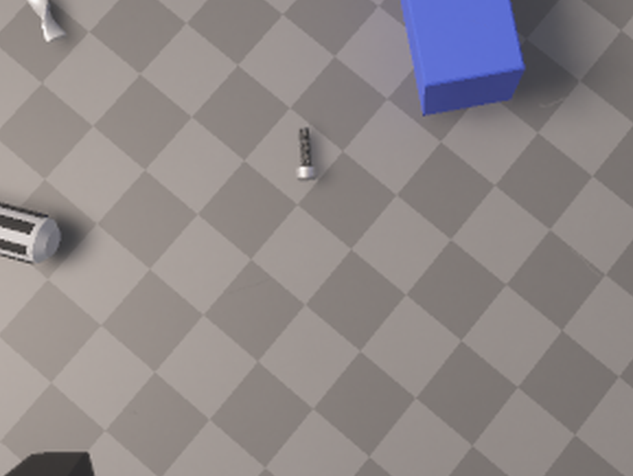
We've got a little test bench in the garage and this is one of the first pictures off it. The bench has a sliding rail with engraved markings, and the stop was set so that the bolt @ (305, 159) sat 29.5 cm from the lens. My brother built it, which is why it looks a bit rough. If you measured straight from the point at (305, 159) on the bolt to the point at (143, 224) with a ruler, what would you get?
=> ~6.1 cm
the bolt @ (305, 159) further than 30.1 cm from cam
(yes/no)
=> No
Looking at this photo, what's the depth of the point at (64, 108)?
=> ~31.2 cm
